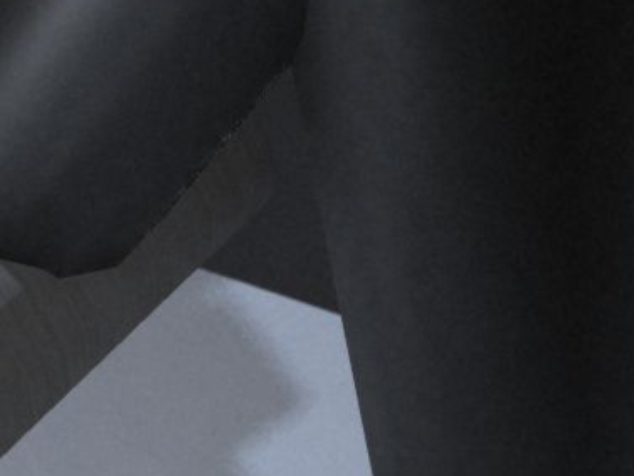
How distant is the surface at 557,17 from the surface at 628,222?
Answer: 3.5 in.
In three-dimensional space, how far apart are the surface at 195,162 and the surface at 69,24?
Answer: 2.4 in.
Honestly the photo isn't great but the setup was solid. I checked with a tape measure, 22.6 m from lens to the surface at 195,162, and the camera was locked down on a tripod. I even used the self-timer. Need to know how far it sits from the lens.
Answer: About 22.6 in, going by the photo. Is 22.6 m a typo?
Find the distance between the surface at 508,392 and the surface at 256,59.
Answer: 4.8 in.
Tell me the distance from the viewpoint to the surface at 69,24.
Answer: 20.7 in.
